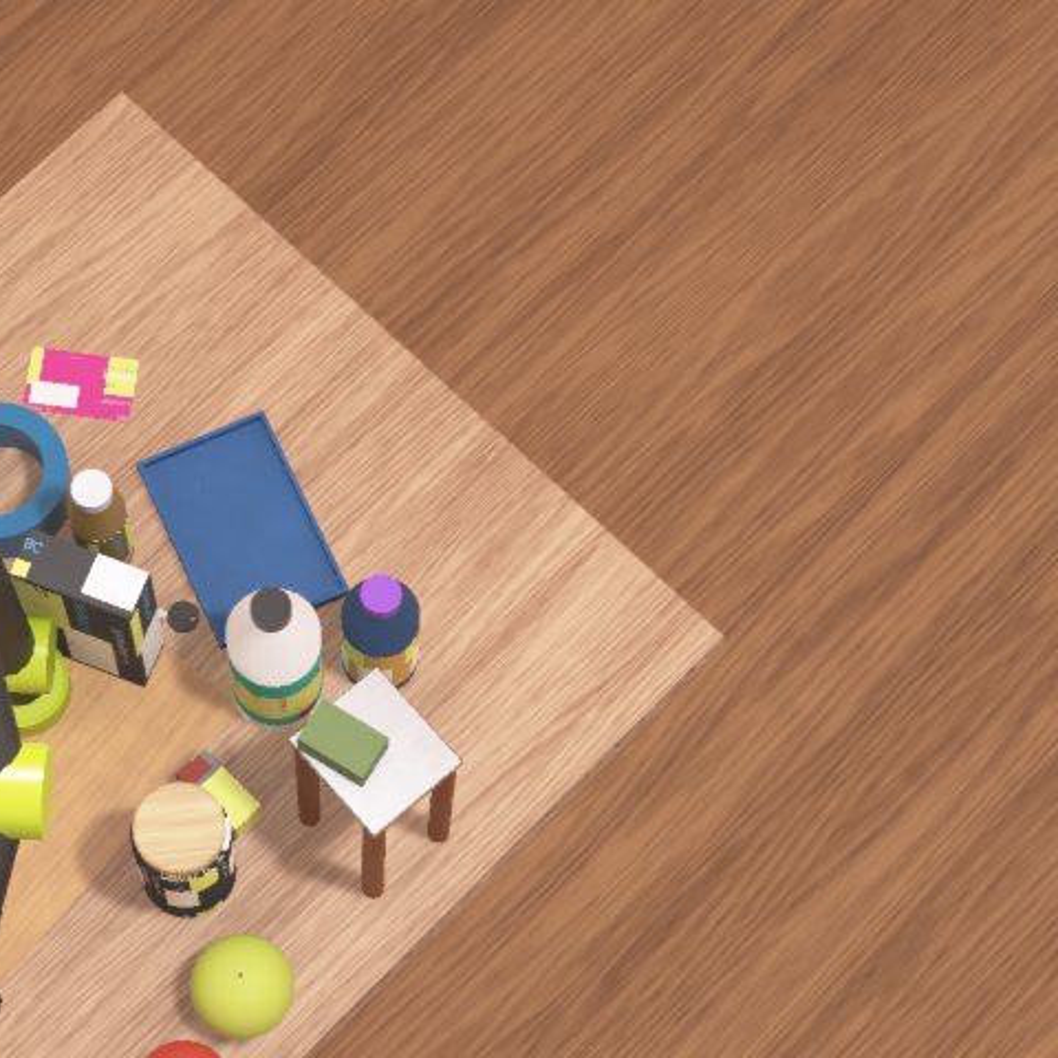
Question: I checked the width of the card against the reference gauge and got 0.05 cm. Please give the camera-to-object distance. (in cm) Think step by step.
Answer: 0.05 cm can't be right, so I'll go by the picture.
True size ≈ 5.2 cm
Edge pixels: (76, 415), (84, 354)
Apparent size = √((84 - 76)² + (415 - 354)²) = 62 px
Focal length ≈ 2990 px
Depth = focal length · true size / apparent size = 2990 · 5.2 / 62 = 250.8 cm
